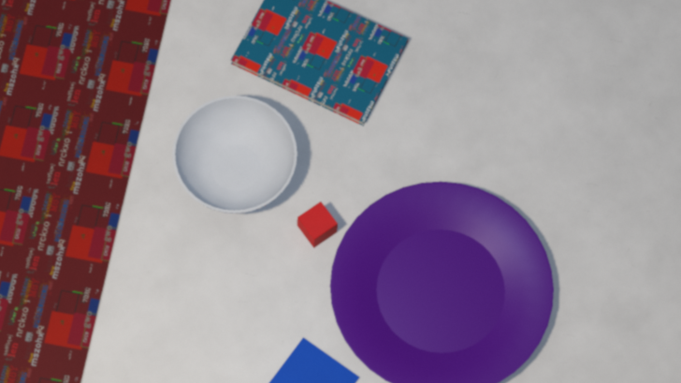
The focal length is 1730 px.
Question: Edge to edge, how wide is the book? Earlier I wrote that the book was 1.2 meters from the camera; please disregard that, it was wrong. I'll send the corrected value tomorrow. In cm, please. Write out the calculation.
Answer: Distance from the camera ≈ 217.5 cm
Edges: (298, 94), (340, 6)
Span in the image = √((340 - 298)² + (94 - 6)²) = 98 px
Actual span = distance from the camera × span in the image / focal length = 217.5 × 98 / 1730 = 12.3 cm
